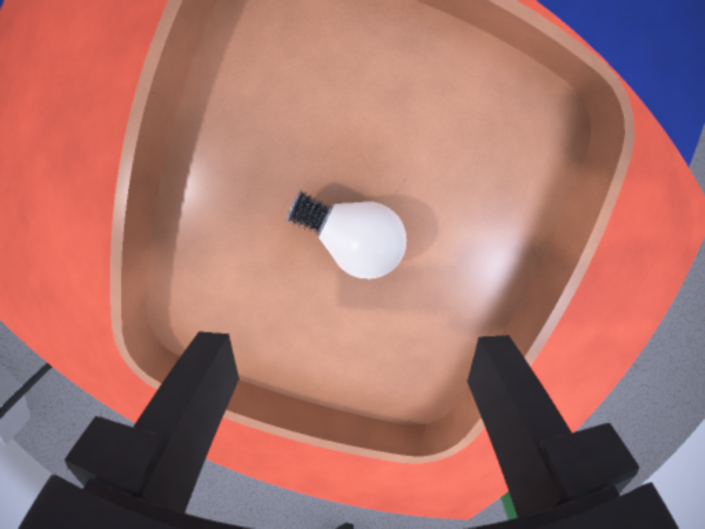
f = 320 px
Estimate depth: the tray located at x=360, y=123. About 12.1 centimetres.
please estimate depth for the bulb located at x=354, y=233 I'd say 10.9 centimetres.
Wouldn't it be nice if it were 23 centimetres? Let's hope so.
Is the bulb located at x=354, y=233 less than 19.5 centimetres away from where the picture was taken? yes
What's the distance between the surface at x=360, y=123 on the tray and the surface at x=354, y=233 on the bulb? Estimated: 4.8 centimetres.
